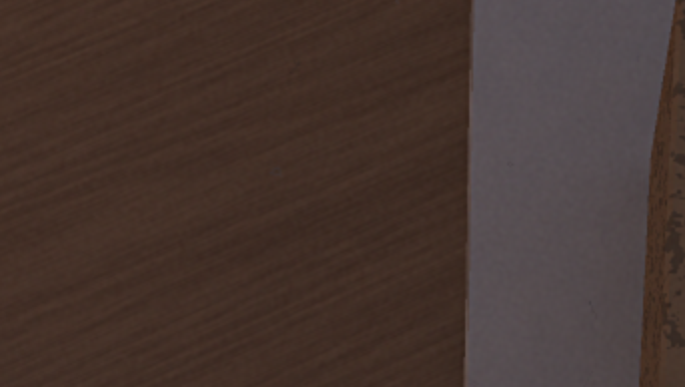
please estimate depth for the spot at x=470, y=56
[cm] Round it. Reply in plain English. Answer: Along the camera's viewing axis, the spot at x=470, y=56 is 61 cm out.
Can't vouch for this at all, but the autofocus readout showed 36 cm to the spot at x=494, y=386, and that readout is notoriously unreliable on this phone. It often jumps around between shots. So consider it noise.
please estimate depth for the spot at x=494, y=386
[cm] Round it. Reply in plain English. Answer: The camera sees the spot at x=494, y=386 at a depth of 55 cm.
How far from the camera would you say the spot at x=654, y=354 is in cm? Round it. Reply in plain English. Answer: The depth at the spot at x=654, y=354 is 52 cm.
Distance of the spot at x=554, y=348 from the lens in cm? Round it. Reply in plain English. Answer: The distance between the lens and the spot at x=554, y=348 is 56 cm.
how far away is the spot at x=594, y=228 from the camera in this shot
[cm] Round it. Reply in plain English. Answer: The depth of the spot at x=594, y=228 is 57 cm.
